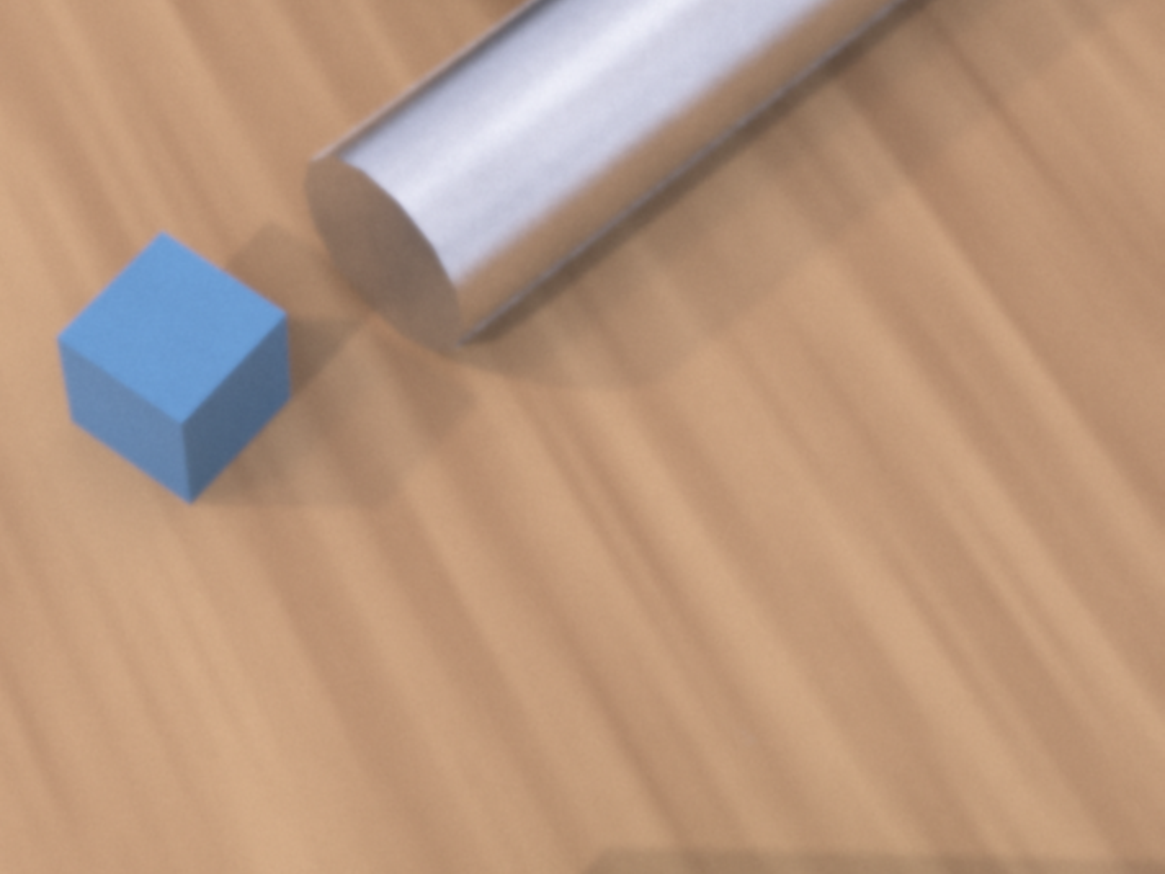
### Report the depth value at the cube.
approximately 30.3 cm

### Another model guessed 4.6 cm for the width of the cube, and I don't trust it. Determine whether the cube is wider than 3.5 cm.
no

